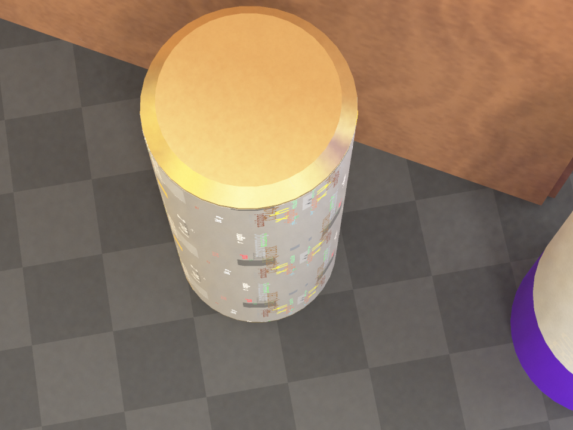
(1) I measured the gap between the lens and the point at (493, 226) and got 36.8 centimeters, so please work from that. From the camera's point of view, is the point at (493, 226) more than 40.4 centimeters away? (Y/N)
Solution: N
